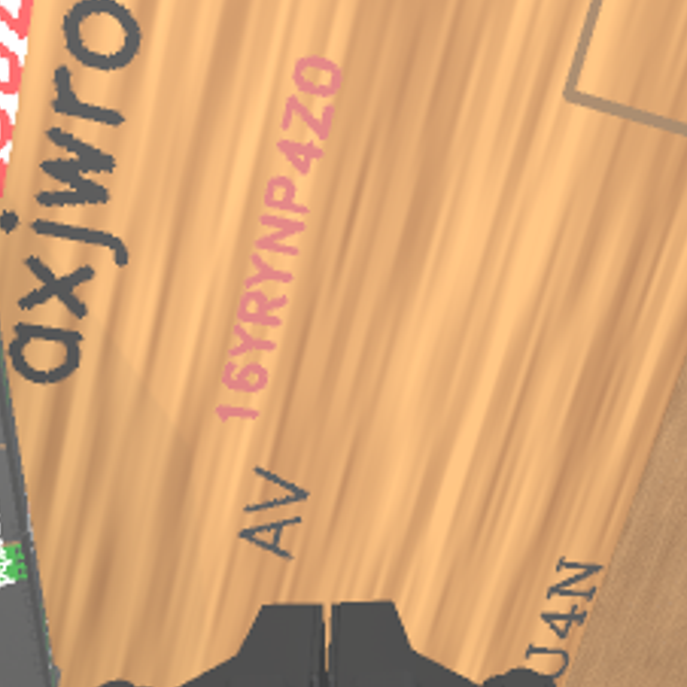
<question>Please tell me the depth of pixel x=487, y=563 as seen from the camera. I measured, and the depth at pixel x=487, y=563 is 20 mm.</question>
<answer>I think there's been a mix-up: it looks like 19.5 centimeters, not 20 mm.</answer>
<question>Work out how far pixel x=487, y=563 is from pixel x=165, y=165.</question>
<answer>9.5 centimeters</answer>
